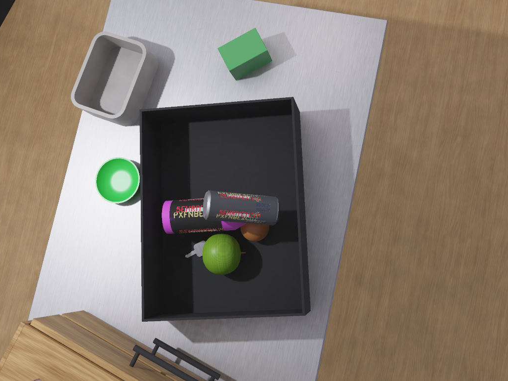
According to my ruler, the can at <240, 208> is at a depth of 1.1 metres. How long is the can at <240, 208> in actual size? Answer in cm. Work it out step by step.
Depth = 110.0 cm (from the question)
Edge pixels: (203, 204), (279, 211)
Size in the image = √((279 − 203)² + (211 − 204)²) = 76 px
Focal length ≈ 640 px
Real size = depth × size in the image / focal length = 110.0 × 76 / 640 = 13.1 cm
